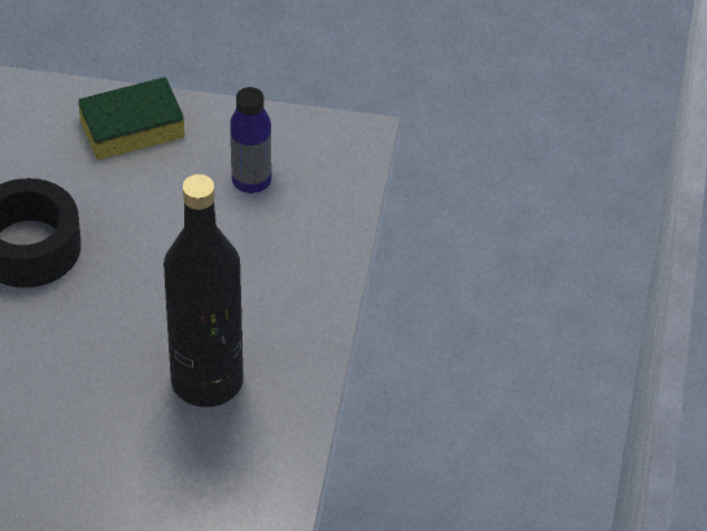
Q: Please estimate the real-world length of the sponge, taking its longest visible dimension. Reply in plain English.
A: Roughly 0.4 feet.
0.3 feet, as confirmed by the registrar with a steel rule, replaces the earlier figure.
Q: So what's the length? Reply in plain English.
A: From what you told me, 0.3 feet.
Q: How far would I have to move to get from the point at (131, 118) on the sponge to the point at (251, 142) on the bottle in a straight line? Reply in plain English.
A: 0.5 feet
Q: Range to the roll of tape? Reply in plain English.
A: It's 7.6 feet away.
